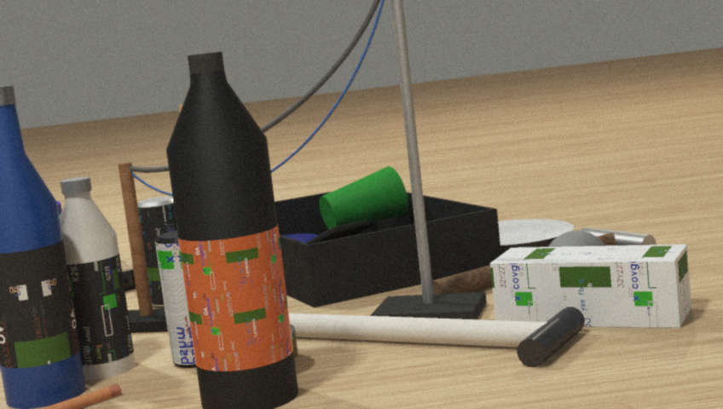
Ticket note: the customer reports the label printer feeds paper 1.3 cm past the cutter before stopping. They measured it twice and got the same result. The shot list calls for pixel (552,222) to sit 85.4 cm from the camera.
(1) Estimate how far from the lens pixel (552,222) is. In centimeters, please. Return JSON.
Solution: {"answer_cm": 162.9}
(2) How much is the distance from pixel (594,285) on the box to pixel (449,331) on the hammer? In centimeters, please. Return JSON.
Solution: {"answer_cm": 15.1}
